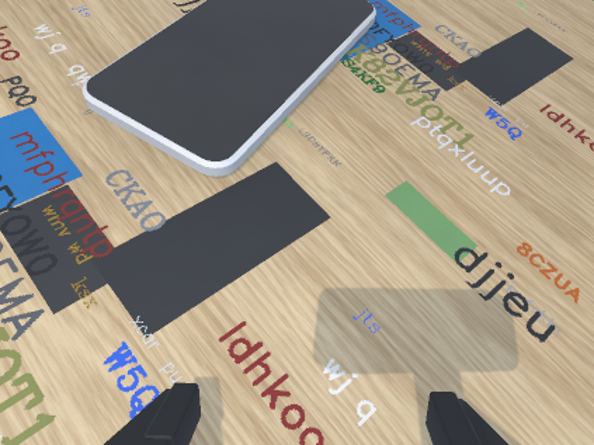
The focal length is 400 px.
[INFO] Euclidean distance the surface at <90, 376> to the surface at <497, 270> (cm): 15.3
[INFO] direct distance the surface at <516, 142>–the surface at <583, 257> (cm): 6.7
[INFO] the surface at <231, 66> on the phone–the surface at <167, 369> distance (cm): 13.9
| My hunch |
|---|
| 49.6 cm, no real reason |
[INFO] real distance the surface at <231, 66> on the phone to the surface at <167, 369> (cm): 13.9
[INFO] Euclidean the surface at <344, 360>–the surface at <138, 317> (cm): 7
